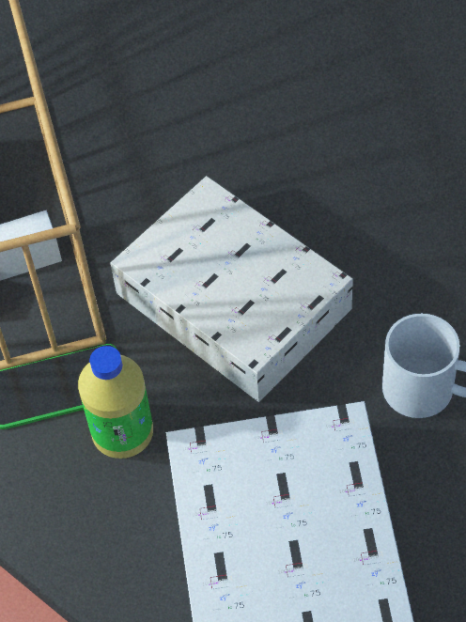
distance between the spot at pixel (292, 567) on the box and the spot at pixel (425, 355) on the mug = 1 ft.
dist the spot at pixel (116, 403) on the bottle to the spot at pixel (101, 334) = 0.5 ft.
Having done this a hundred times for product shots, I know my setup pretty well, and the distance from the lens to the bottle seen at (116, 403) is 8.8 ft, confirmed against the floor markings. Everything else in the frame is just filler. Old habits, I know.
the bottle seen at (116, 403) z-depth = 8.8 ft.
